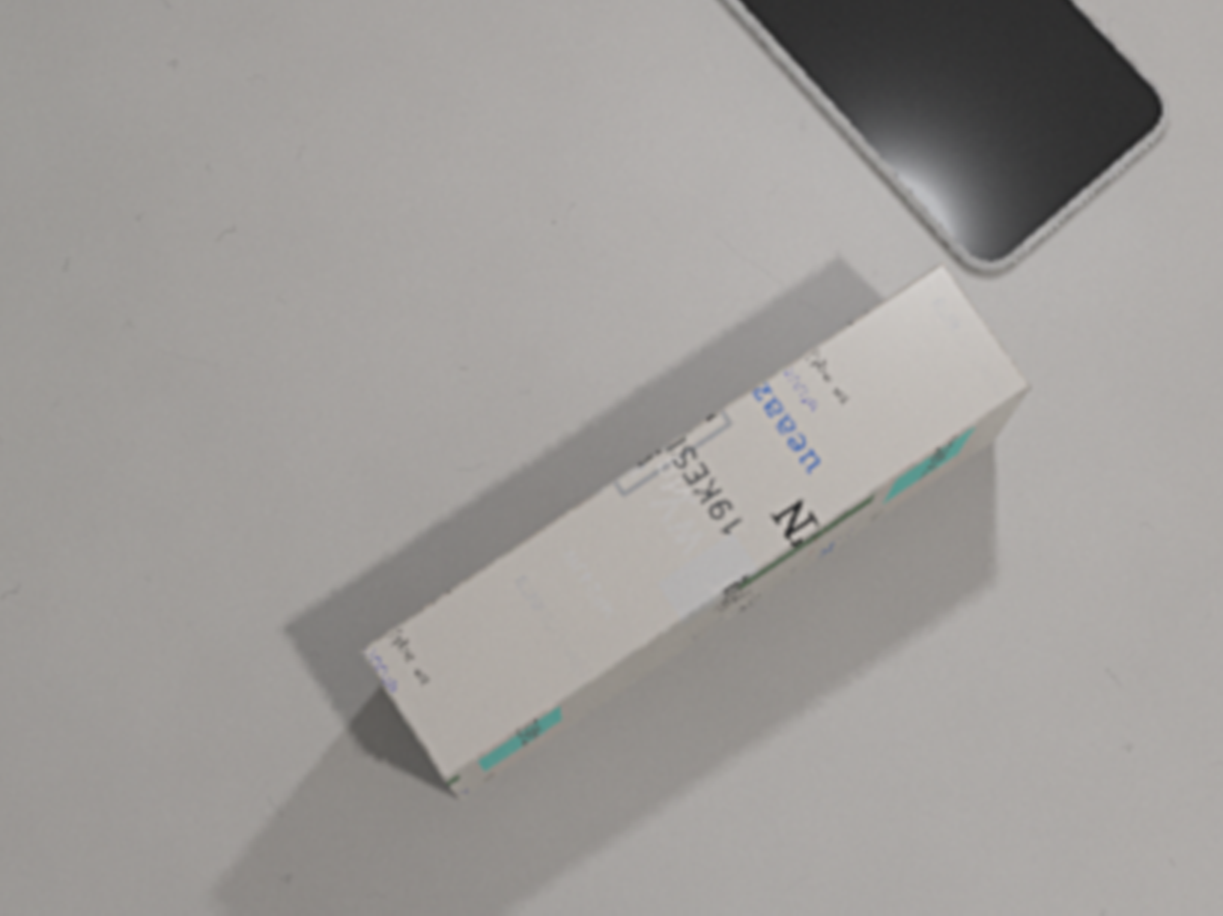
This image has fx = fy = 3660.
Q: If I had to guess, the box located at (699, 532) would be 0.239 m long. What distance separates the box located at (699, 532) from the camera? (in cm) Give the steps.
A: True size ≈ 17.5 cm
Edge pixels: (408, 725), (994, 335)
Size in pixels = √((994 - 408)² + (725 - 335)²) = 704 px
Distance from the camera = focal length × true size / size in pixels = 3660 × 17.5 / 704 = 91.0 cm
